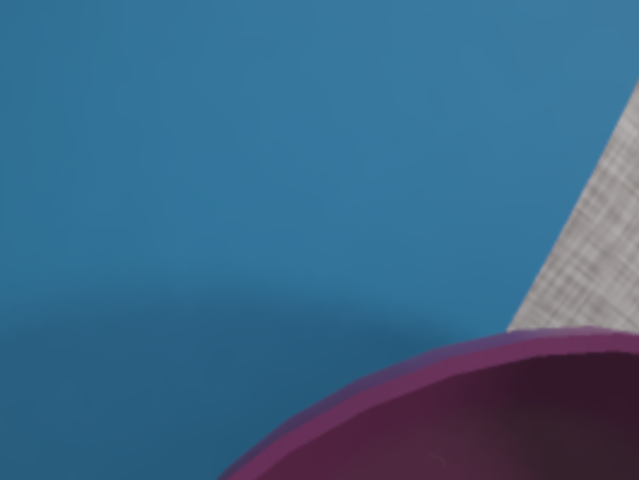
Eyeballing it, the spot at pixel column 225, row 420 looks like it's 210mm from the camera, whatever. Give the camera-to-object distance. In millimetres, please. 156
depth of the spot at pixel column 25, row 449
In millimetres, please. 153
